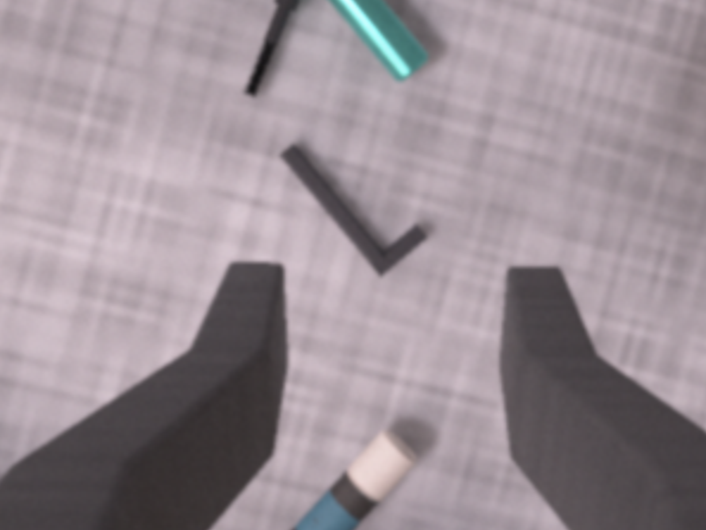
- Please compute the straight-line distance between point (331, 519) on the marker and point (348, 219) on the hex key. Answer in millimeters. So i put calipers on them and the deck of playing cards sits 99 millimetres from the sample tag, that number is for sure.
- It comes to 75 millimetres.
